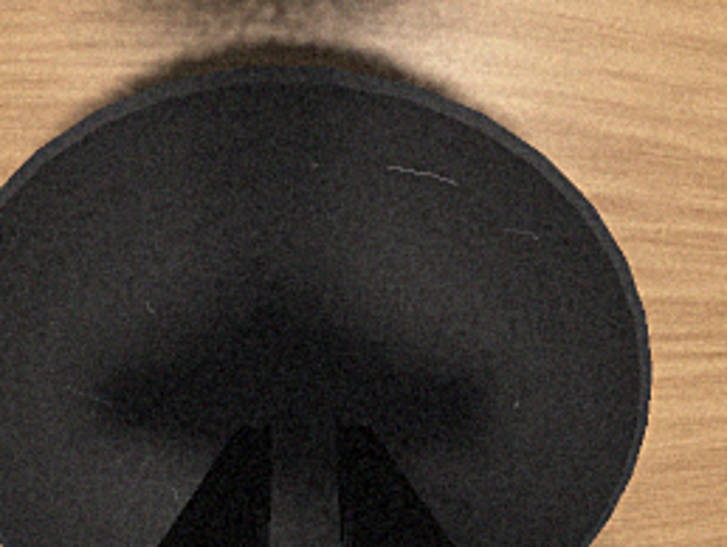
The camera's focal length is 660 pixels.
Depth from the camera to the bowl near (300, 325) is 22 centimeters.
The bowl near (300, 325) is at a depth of 22 centimeters.
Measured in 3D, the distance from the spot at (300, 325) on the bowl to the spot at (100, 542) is 11.6 centimeters.
